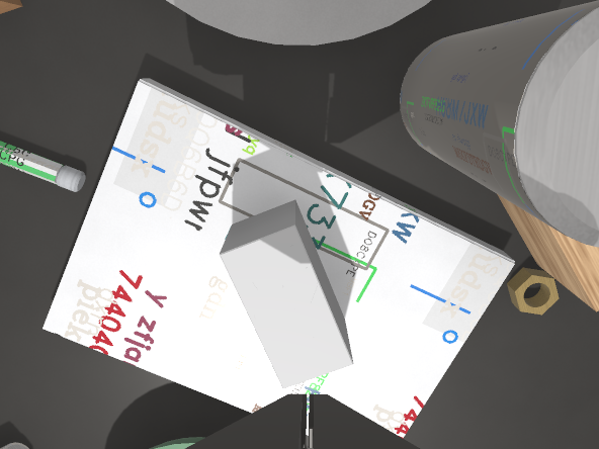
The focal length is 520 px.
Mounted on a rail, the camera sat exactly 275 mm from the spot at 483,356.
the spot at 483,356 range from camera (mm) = 275
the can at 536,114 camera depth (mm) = 105
